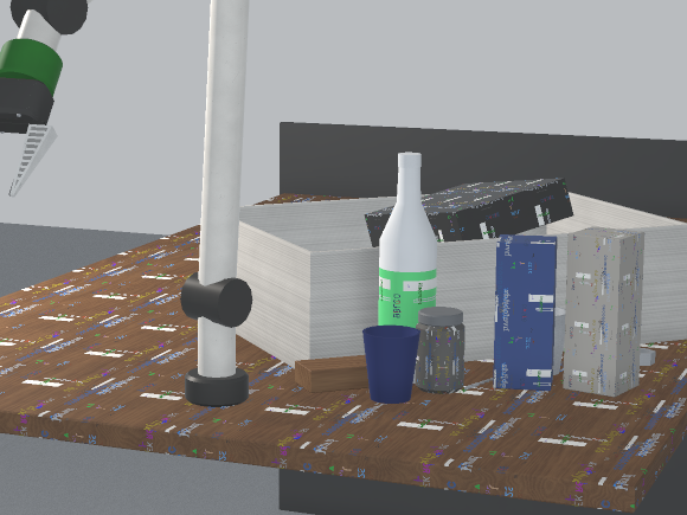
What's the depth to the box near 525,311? 2.33 m
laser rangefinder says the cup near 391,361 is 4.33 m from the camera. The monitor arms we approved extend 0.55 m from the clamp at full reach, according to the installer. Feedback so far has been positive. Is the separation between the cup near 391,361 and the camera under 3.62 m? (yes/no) no
